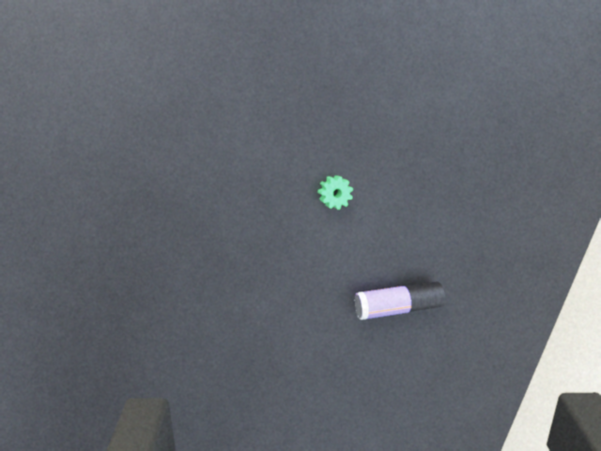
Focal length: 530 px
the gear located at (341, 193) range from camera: 40.4 centimeters
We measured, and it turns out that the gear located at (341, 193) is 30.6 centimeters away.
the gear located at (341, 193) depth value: 30.6 centimeters
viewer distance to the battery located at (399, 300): 31.7 centimeters
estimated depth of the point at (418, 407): 35.2 centimeters
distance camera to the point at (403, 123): 31.4 centimeters
